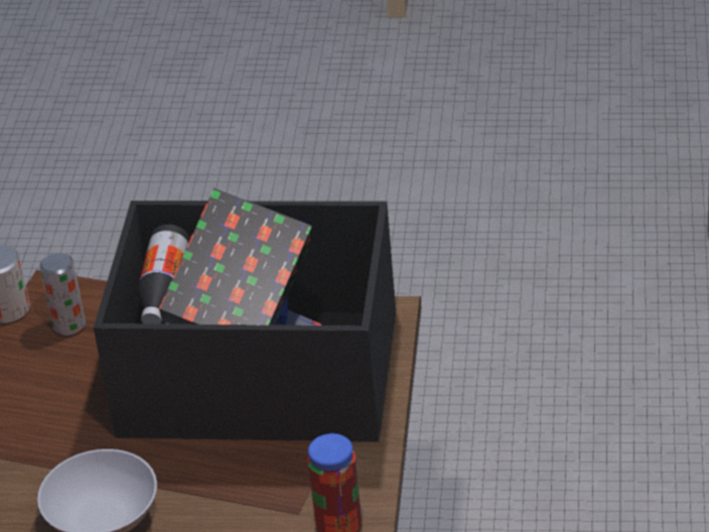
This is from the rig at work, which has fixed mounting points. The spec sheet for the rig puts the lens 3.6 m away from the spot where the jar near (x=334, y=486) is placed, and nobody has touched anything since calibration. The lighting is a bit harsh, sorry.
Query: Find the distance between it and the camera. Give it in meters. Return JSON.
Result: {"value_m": 3.6}
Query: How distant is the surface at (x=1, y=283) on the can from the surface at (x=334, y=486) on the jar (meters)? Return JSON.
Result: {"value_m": 0.89}
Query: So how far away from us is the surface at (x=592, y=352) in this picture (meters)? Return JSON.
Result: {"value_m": 5.33}
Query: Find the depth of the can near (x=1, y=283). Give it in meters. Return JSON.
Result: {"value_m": 4.13}
